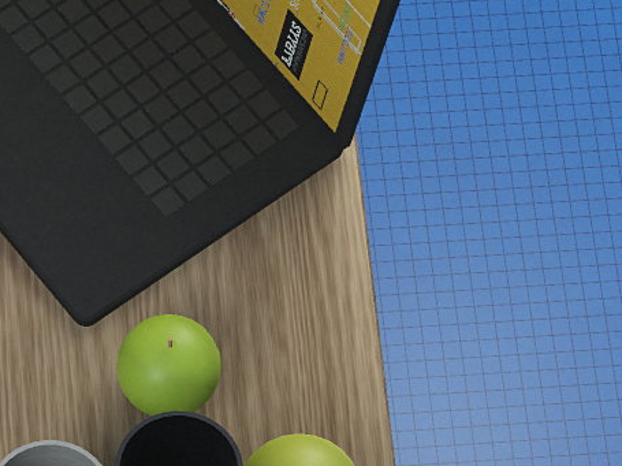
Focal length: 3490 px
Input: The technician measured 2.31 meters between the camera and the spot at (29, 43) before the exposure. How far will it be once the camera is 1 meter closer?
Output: 1.31 meters
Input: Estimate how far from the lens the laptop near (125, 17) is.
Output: 2.32 meters
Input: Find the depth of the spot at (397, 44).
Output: 3.16 meters
